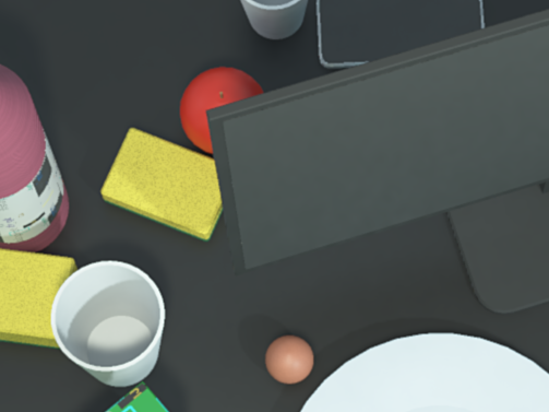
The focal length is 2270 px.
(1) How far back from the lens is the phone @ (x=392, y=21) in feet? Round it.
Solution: 7
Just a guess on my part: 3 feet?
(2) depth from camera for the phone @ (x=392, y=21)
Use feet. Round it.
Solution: 7
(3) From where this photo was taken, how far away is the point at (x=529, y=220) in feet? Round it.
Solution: 6
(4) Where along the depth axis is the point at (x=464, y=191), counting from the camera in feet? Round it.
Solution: 6
